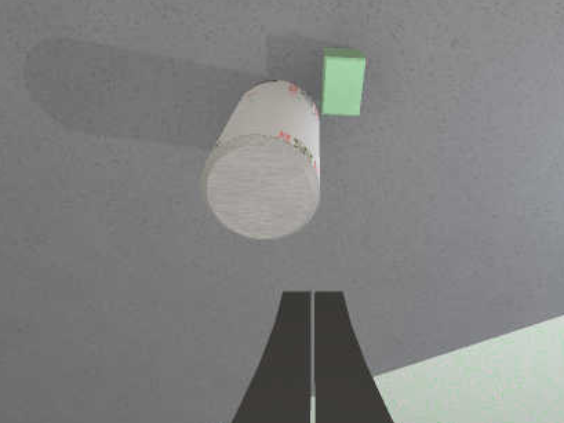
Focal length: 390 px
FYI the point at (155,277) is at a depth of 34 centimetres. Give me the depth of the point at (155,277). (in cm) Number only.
34
